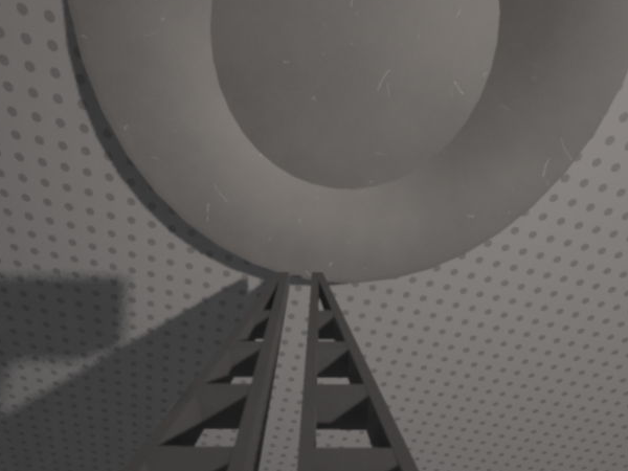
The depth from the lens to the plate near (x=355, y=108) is 125 mm.
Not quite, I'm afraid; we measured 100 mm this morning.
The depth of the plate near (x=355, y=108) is 100 mm.
